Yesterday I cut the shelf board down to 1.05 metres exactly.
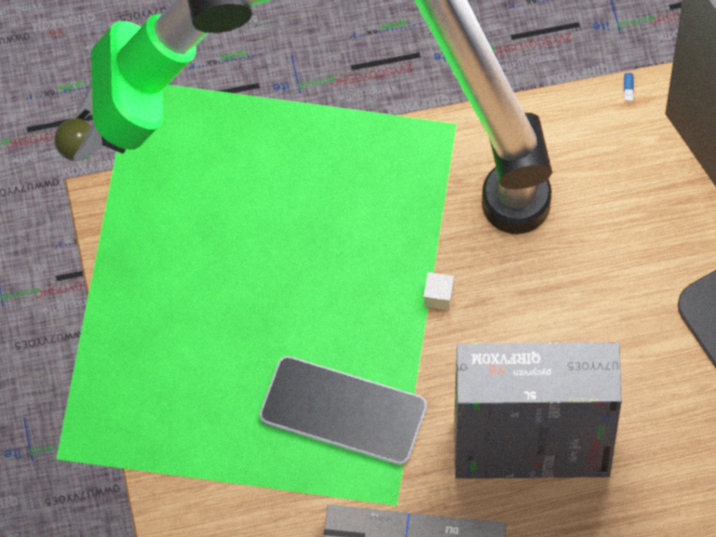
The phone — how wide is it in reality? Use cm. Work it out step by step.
Distance from the camera: about 361.5 cm
Endpoints: (332, 445), (354, 376)
Size in the image = sqrt((354 - 332)^2 + (445 - 376)^2) = 72 px
Focal length: about 3600 px
True size = distance from the camera * size in the image / focal length = 361.5 * 72 / 3600 = 7.2 cm
